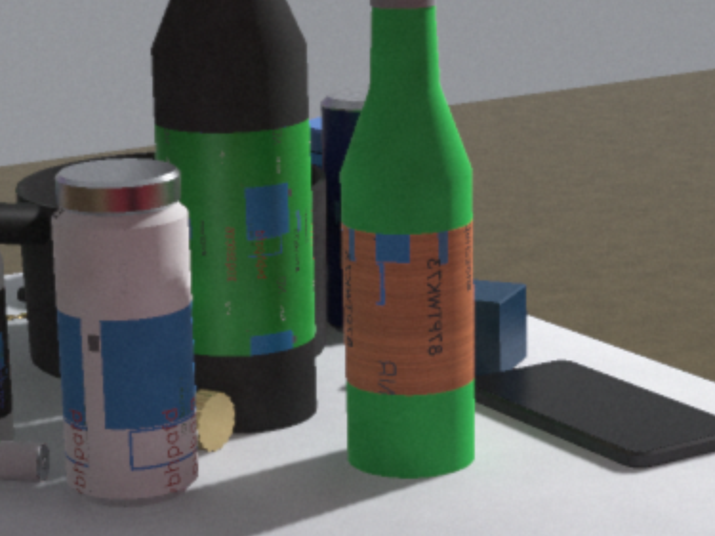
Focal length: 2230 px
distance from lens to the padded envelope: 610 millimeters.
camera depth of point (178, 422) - 994 millimeters
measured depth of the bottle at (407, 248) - 1000 millimeters
